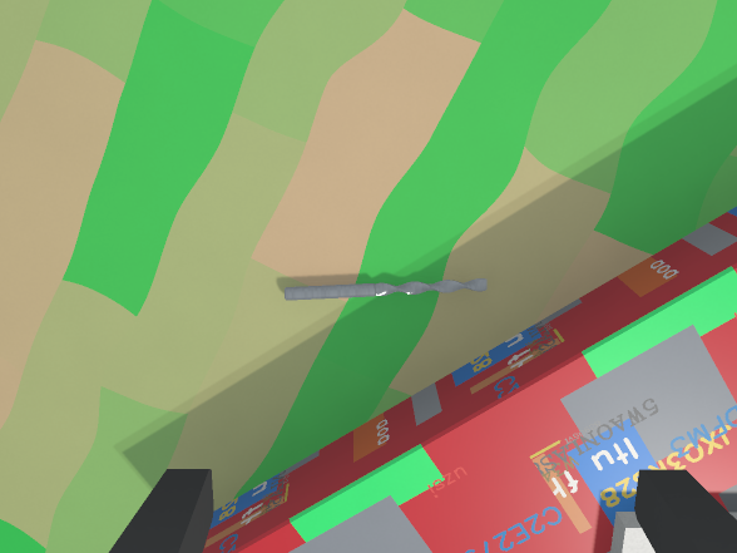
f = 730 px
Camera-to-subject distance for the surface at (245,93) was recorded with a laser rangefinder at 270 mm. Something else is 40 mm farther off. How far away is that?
310 mm

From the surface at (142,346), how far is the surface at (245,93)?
111 mm

